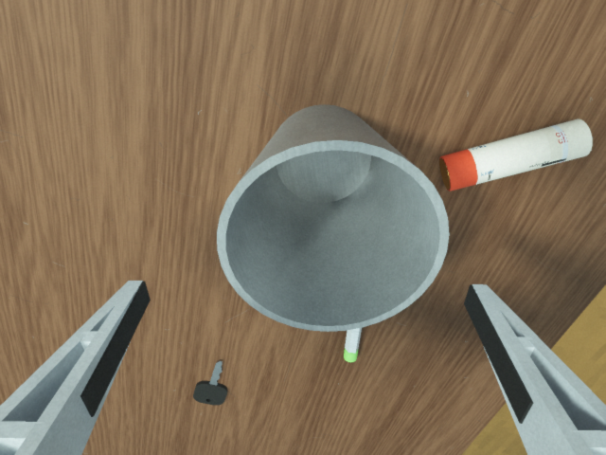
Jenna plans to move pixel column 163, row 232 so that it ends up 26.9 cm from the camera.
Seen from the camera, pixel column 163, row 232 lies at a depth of 22.9 cm.
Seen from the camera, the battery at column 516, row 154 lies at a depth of 18.4 cm.
